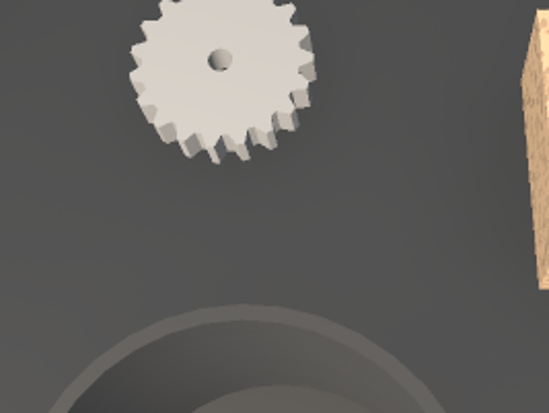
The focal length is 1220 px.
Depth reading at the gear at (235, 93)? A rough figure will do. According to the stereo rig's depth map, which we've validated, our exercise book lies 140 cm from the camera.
roughly 32 cm

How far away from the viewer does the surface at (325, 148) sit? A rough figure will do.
roughly 33 cm

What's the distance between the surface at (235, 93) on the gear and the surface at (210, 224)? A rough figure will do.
roughly 4 cm

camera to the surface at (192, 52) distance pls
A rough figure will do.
roughly 33 cm

